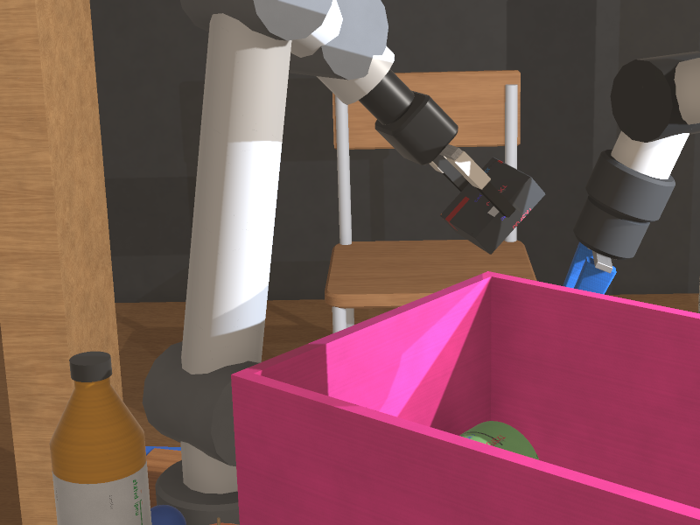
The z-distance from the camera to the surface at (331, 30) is 46 in.
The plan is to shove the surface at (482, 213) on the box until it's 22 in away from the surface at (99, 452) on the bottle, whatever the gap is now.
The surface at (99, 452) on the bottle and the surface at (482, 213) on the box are 21 in apart.
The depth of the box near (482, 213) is 52 in.
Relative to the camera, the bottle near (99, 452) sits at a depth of 37 in.
